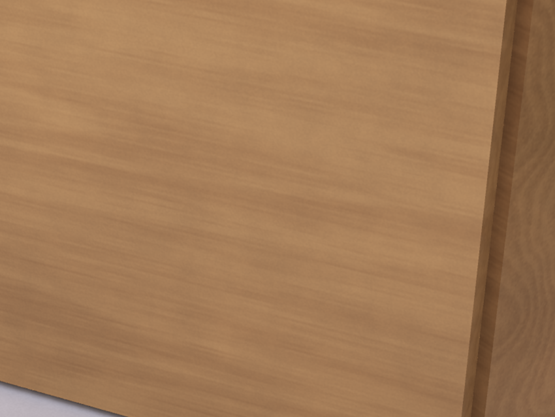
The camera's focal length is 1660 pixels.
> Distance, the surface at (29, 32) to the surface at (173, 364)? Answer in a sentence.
They're about 11.9 centimeters apart.
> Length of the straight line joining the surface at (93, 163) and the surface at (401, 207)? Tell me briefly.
Around 9.8 centimeters, point to point.
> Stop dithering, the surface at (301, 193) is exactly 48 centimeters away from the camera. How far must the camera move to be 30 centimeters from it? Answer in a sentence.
That comes to 18 centimeters.
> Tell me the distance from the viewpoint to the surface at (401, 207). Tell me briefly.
47 centimeters from the camera.
